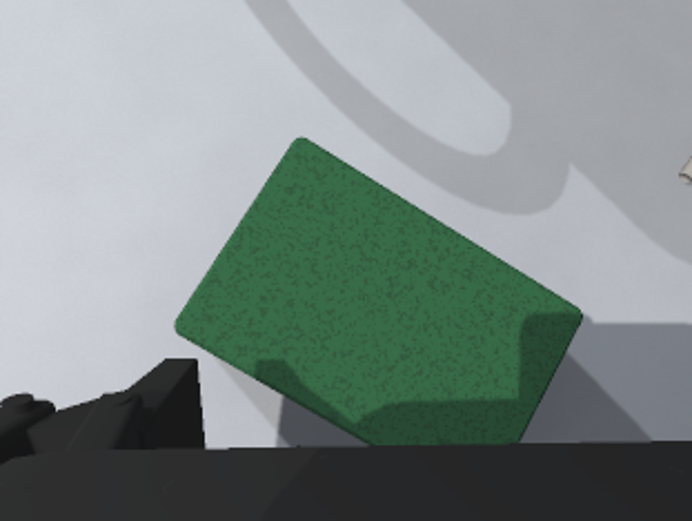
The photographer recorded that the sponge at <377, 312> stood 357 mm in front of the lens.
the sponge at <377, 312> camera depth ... 357 mm
